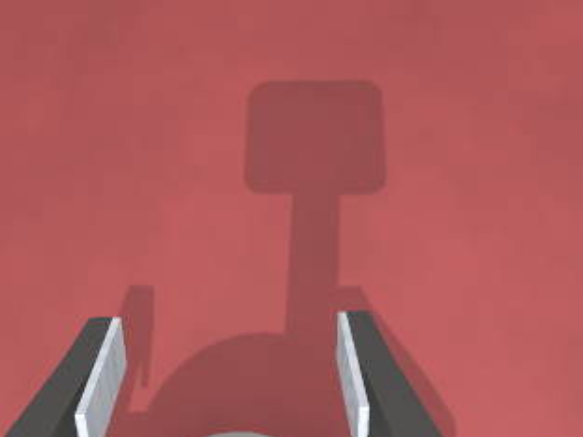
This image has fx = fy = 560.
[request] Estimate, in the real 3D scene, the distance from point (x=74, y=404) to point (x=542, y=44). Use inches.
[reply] 8.4
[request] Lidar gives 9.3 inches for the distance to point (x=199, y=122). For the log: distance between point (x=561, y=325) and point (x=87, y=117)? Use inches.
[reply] 8
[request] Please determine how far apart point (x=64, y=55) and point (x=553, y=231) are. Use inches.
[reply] 8.8
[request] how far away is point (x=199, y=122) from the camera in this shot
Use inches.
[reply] 9.3
